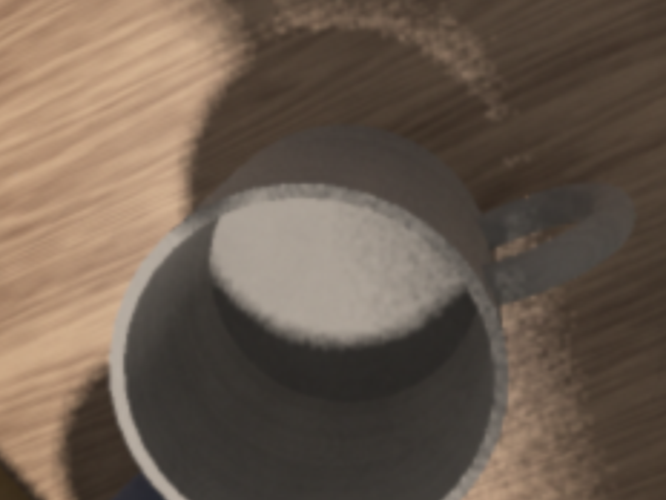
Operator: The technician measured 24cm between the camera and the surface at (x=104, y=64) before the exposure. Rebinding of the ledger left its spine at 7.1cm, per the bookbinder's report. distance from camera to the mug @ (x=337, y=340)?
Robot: ~24.6cm
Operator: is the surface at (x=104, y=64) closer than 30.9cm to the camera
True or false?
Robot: True
